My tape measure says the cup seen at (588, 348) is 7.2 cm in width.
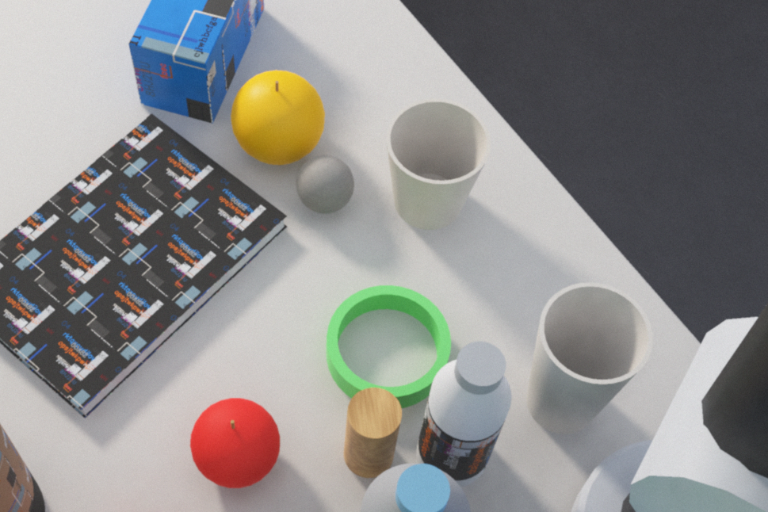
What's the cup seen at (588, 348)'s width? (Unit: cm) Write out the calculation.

Physical span: about 7.2 cm, as given
So the width is 7.2 cm.
